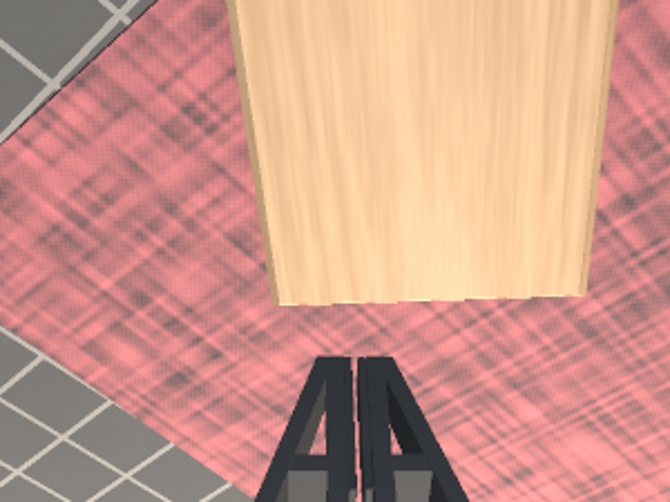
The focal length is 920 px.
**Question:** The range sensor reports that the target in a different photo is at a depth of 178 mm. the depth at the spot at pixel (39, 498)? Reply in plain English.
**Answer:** Approximately 282 mm.

